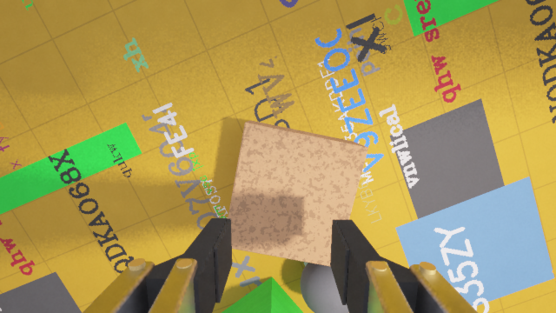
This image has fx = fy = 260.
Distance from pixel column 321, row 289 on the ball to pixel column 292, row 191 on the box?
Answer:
66 millimetres
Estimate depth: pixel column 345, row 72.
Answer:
172 millimetres
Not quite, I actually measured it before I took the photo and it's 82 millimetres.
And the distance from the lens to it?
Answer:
82 millimetres
